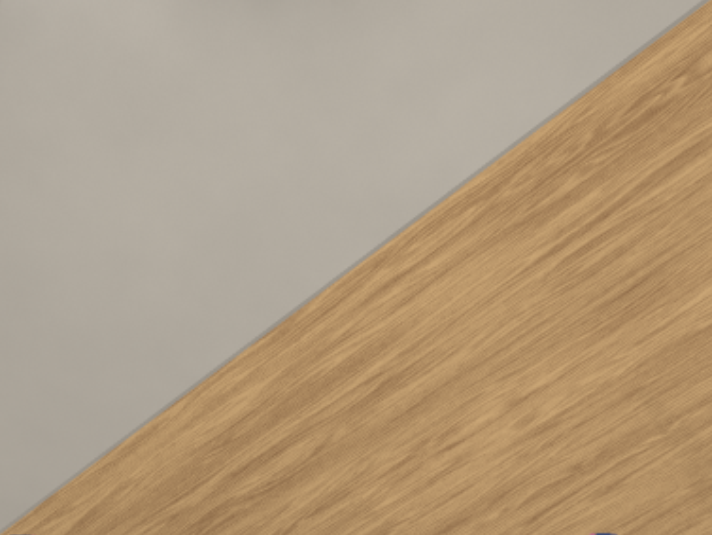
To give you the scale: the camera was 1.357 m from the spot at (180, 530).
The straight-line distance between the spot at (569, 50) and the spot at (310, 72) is 0.095 m.
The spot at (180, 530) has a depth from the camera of 1.357 m.
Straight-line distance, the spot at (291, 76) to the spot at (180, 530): 1.258 m.
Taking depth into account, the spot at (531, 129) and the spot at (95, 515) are 1.303 m apart.
